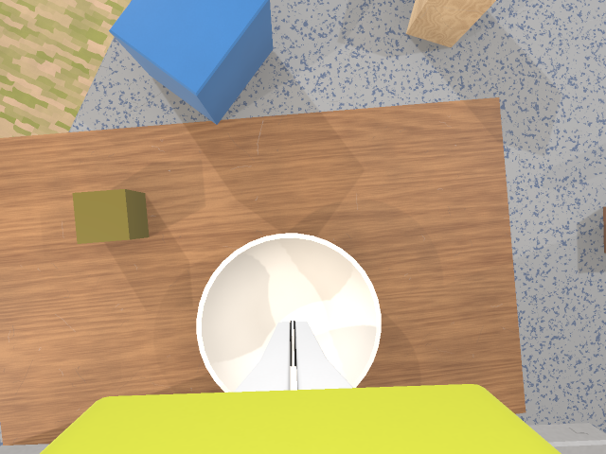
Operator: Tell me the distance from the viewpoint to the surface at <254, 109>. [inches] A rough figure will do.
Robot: 10 inches
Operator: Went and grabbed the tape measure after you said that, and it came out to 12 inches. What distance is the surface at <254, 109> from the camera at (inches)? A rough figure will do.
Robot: 12 inches
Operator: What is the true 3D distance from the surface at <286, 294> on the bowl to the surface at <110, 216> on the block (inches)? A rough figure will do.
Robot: 6 inches
